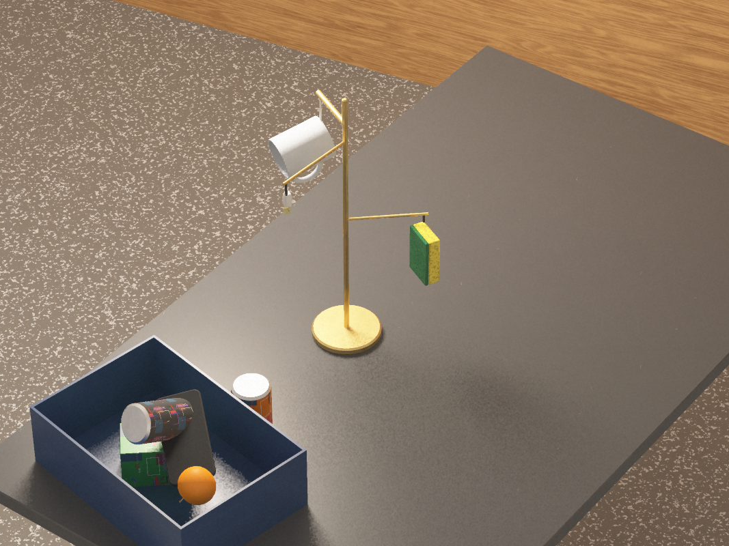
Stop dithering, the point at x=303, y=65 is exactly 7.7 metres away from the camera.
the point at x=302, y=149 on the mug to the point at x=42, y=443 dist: 0.72 metres.
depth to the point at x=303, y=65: 7.7 metres.
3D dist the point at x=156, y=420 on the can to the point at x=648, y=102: 2.77 metres.
